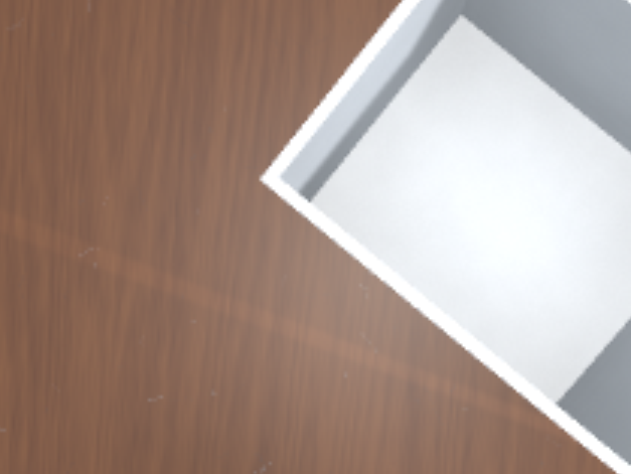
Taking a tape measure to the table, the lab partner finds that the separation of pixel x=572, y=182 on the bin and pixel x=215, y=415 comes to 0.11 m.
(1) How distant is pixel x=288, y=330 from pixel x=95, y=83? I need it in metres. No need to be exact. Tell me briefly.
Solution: I get 0.08 m.
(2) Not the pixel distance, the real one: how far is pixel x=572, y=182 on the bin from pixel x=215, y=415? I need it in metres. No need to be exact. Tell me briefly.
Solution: No need to estimate: it's 0.11 m.
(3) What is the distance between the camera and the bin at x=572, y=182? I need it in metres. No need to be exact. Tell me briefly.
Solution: The depth is 0.21 m.
